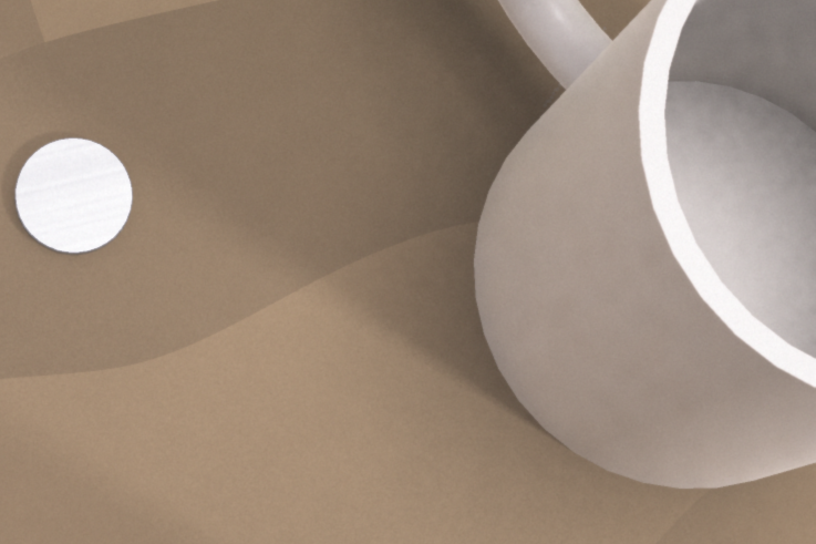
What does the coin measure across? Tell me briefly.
The width across the coin works out to 1.8 centimeters.

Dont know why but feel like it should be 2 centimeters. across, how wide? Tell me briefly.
The true width of the coin is 1.8 centimeters.

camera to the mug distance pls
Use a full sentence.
Seen from the camera, the mug lies at a depth of 31.7 centimeters.

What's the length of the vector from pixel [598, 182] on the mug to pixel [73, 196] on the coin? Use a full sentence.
In the real scene, pixel [598, 182] on the mug and pixel [73, 196] on the coin are separated by 10.3 centimeters, point to point.

